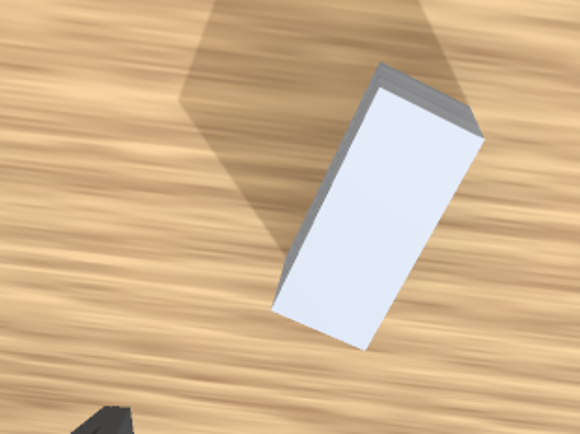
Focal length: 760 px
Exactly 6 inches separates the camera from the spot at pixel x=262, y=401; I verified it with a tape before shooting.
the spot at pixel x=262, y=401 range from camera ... 6 inches
